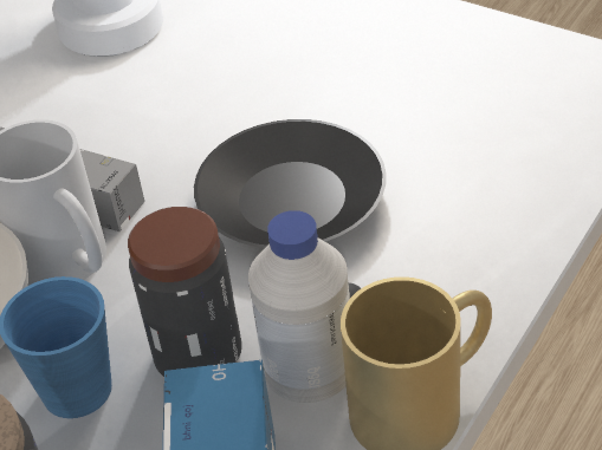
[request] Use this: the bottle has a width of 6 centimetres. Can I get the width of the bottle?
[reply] 6 centimetres
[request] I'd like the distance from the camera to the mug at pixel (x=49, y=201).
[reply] 85 centimetres
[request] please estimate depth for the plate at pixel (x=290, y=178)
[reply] 99 centimetres
